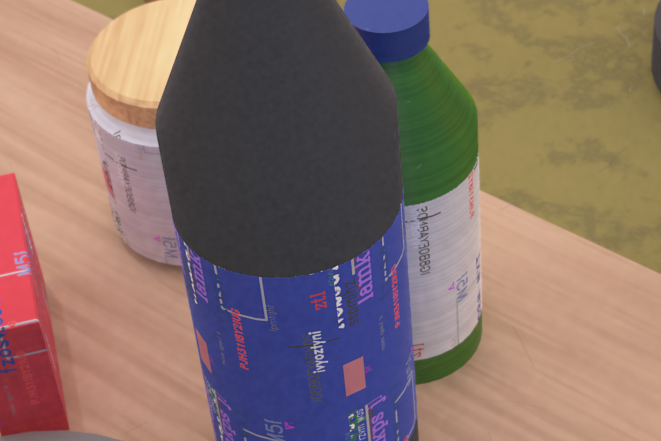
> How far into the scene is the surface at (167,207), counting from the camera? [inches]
Roughly 28.1 inches
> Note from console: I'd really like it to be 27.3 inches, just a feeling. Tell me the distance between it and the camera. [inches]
Roughly 28.1 inches
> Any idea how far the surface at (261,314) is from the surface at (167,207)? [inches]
Roughly 7.3 inches
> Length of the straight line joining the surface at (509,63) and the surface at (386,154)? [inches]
Roughly 13 inches
